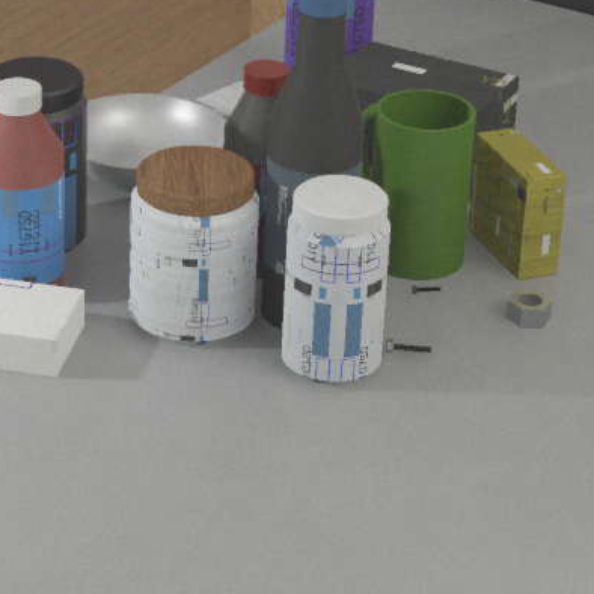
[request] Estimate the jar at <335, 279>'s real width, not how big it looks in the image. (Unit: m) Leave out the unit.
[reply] 0.06
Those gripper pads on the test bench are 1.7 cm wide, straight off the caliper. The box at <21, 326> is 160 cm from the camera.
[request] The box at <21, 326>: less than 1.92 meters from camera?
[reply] Yes.
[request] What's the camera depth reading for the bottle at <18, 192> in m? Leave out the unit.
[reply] 1.64
